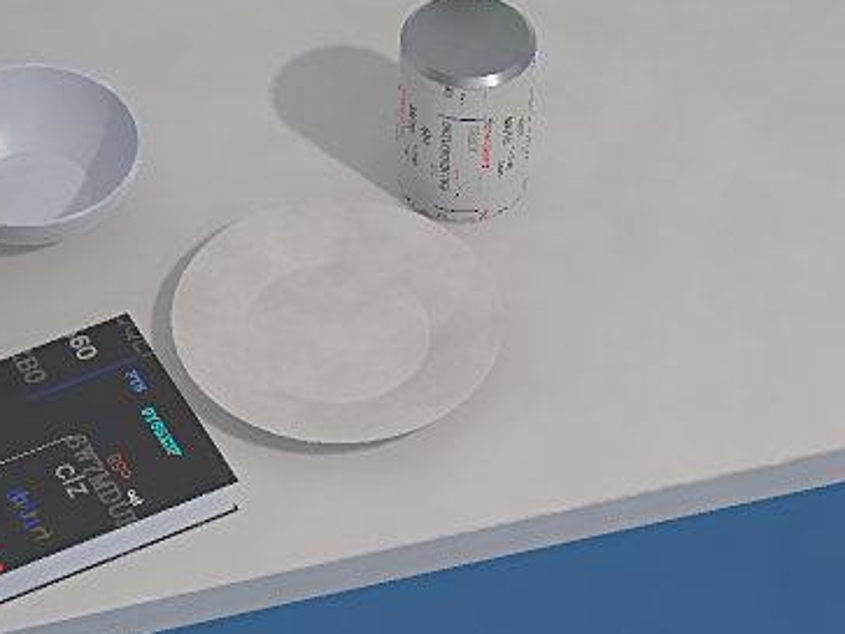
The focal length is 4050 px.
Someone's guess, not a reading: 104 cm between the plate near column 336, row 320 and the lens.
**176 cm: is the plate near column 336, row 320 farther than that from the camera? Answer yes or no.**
yes

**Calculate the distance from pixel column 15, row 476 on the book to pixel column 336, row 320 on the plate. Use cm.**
roughly 21 cm

